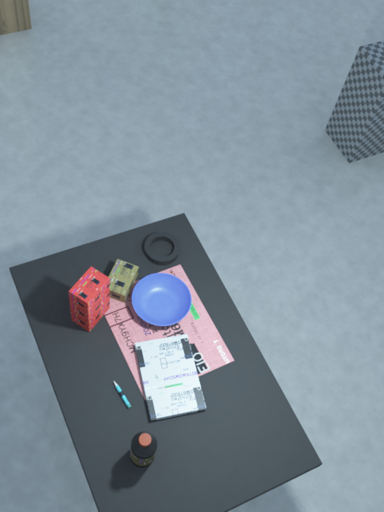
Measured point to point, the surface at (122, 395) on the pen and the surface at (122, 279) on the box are 0.3 metres apart.
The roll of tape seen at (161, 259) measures 0.1 metres across.
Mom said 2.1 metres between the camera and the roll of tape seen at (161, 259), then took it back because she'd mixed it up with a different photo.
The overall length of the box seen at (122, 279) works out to 0.1 metres.
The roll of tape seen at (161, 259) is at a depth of 1.9 metres.
